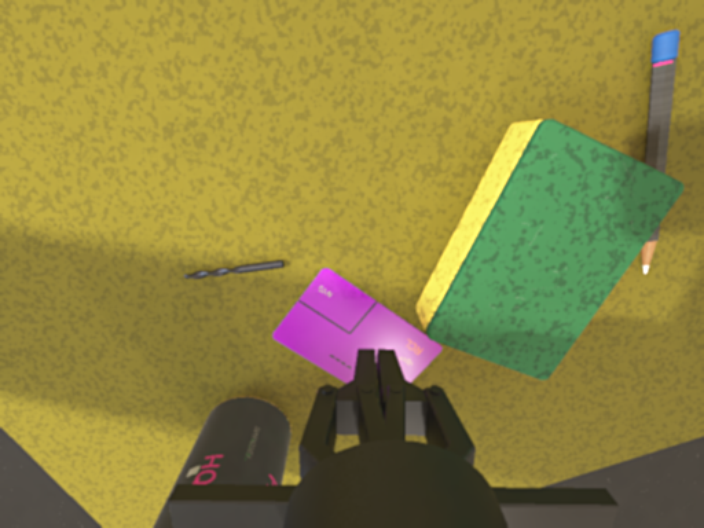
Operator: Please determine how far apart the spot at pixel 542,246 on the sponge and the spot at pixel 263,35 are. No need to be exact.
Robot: roughly 15 cm
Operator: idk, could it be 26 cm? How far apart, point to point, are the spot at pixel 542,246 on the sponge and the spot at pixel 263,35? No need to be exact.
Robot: roughly 15 cm
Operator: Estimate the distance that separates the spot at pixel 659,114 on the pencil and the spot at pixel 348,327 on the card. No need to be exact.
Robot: roughly 18 cm
